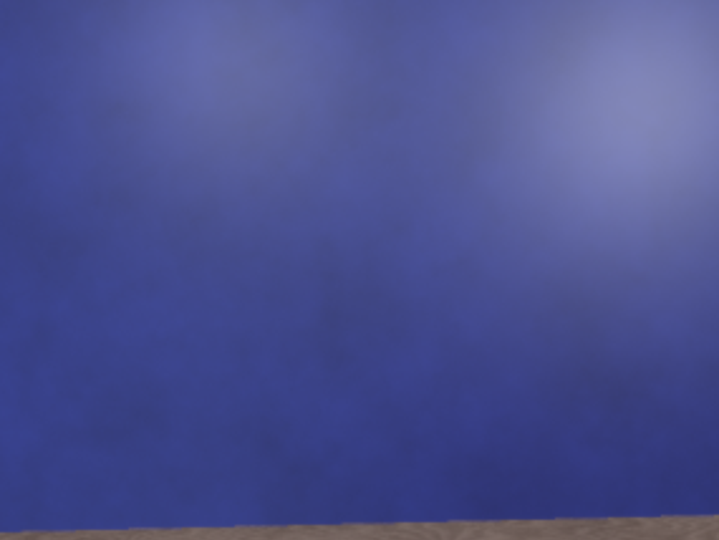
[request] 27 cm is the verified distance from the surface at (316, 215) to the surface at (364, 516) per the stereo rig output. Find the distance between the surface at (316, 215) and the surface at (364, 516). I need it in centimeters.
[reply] 27
